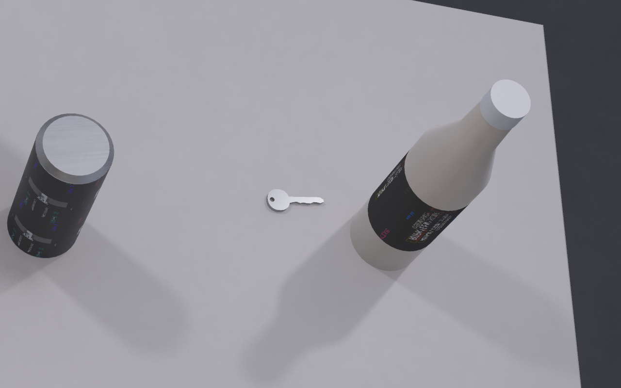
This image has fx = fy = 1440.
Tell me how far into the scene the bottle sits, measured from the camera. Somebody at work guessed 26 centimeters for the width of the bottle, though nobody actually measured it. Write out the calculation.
Actual span ≈ 5.9 cm
Opposite edges: (413, 145), (471, 201)
Span in pixels = sqrt((471 - 413)^2 + (201 - 145)^2) = 81 px
Depth = focal length * actual span / span in pixels = 1440 * 5.9 / 81 = 104.9 cm
